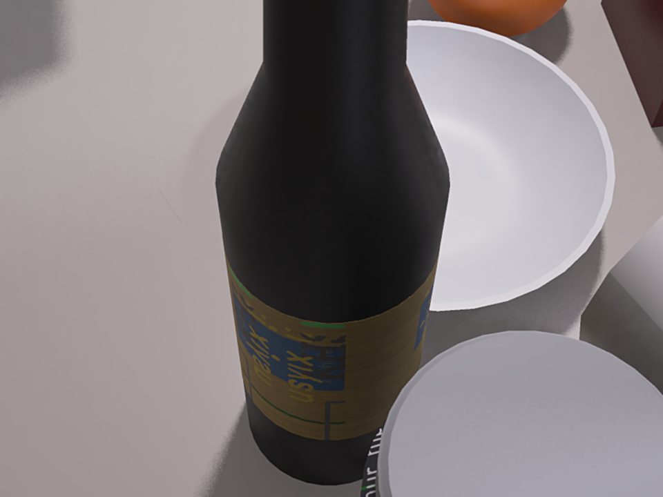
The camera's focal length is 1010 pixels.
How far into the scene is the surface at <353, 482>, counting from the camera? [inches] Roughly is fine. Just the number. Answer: 14
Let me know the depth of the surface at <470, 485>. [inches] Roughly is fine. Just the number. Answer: 8
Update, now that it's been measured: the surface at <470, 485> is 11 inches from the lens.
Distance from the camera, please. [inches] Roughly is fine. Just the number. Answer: 11
